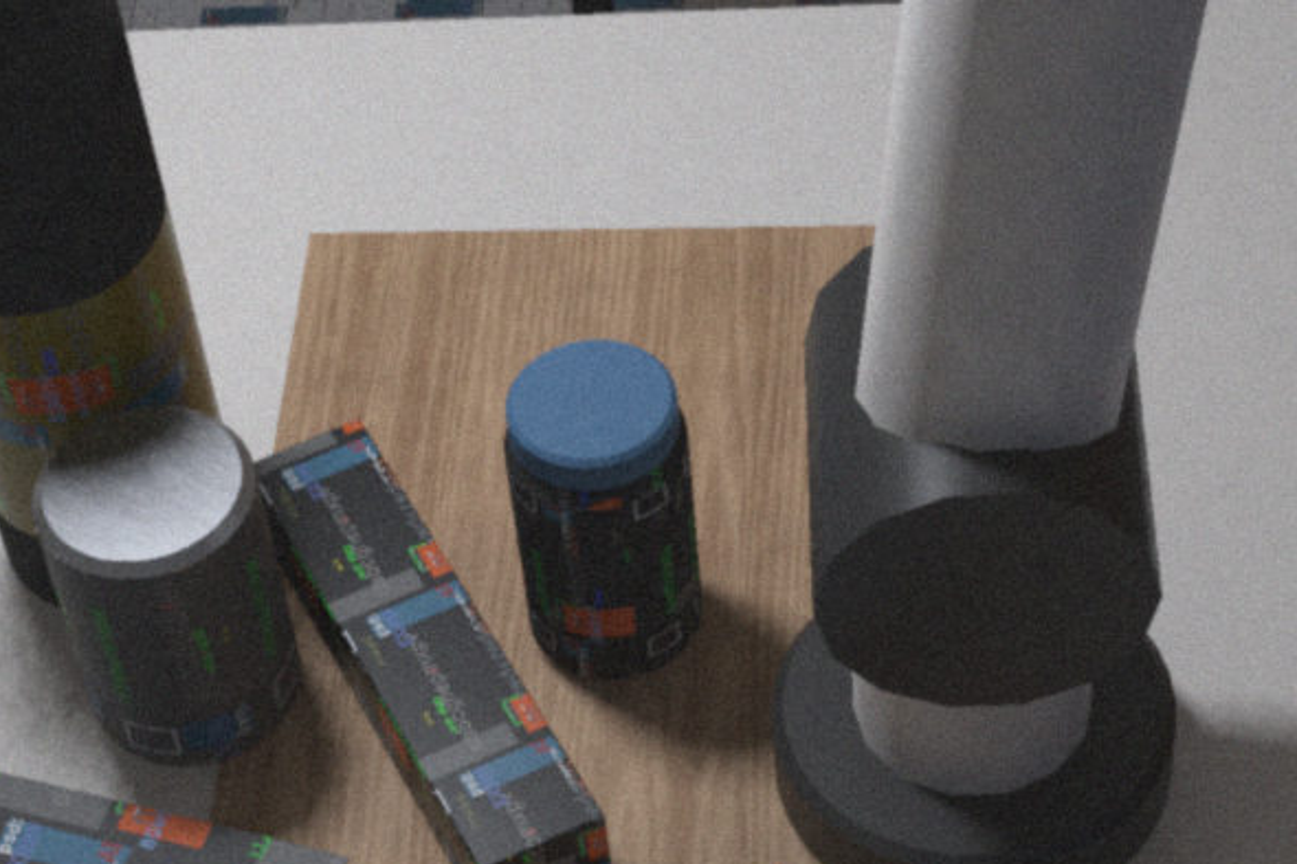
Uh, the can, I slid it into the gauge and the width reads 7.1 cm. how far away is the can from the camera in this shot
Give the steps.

Physical size = 7.1 cm (from the question)
Endpoints: (67, 619), (274, 554)
Size in the image = √((274 - 67)² + (619 - 554)²) = 217 px
Focal length ≈ 3370 px
Depth = focal length · physical size / size in the image = 3370 · 7.1 / 217 = 110.3 cm
